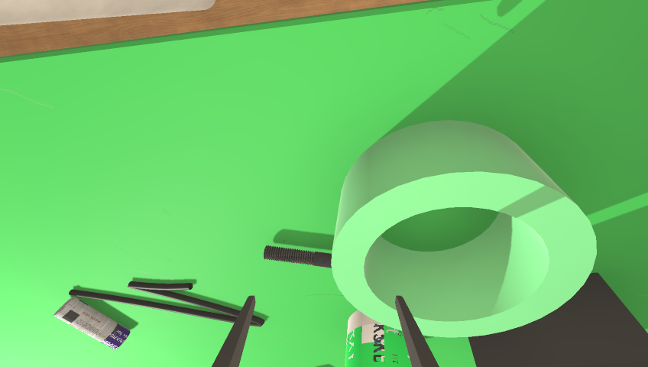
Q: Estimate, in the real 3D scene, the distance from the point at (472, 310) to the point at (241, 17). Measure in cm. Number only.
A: 76.7
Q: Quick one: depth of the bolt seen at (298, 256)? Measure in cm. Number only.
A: 18.8
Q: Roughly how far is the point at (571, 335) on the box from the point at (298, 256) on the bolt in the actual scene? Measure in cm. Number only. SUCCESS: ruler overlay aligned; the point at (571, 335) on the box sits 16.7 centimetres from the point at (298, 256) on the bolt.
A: 16.7
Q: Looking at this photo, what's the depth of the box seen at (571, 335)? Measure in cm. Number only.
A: 15.8
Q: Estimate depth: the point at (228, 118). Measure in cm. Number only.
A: 15.3
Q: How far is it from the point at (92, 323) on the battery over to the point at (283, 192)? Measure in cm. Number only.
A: 28.7
